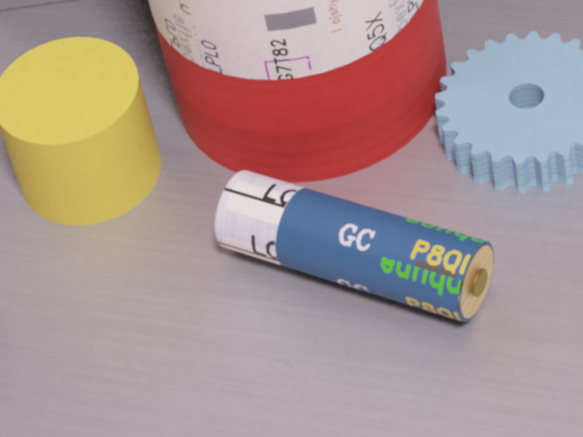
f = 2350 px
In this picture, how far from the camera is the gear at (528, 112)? 62.2 cm.
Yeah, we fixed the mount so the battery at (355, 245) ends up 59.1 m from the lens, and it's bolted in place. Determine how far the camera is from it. That 59.1 m doesn't fit this picture. I'd estimate 59.1 cm.
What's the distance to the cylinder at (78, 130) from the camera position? Somewhere near 61.3 cm.
